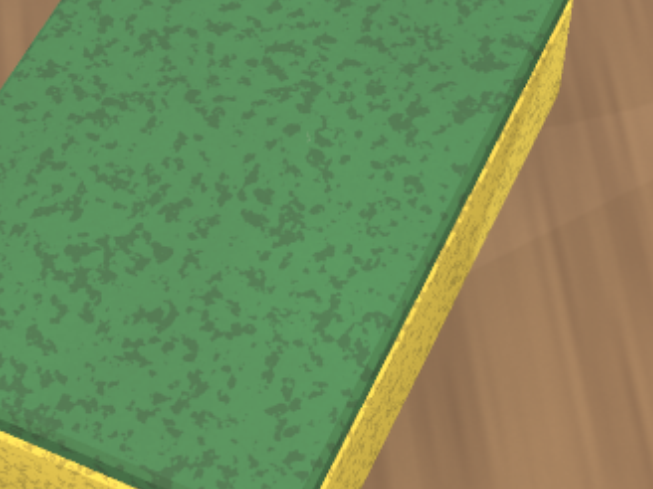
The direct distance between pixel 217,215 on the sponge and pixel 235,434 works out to 3.4 cm.
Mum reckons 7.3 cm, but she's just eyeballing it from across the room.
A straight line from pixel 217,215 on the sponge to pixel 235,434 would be 3.4 cm long.
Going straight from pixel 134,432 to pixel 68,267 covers 2.7 cm.
